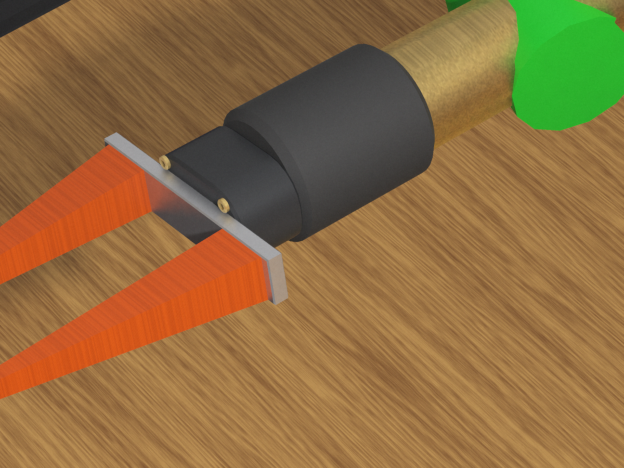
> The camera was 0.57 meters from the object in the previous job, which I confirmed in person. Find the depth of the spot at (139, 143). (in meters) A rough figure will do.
1.29
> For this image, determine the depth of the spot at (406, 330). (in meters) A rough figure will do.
1.2
